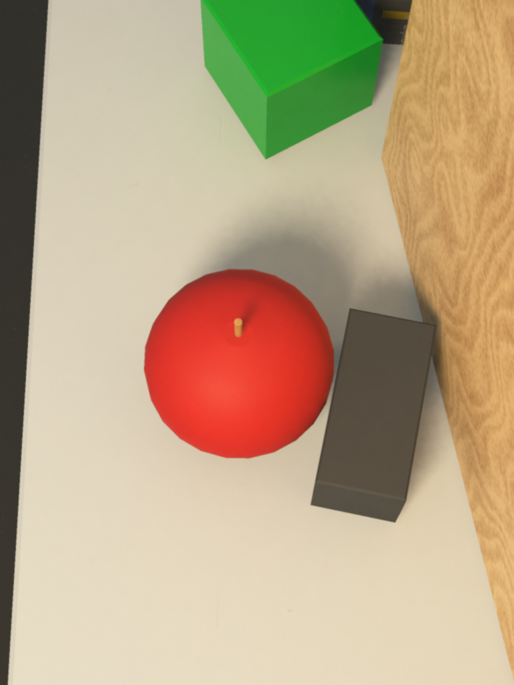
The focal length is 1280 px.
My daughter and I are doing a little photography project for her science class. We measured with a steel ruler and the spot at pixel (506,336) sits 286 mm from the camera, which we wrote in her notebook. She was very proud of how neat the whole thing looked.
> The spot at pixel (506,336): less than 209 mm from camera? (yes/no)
no
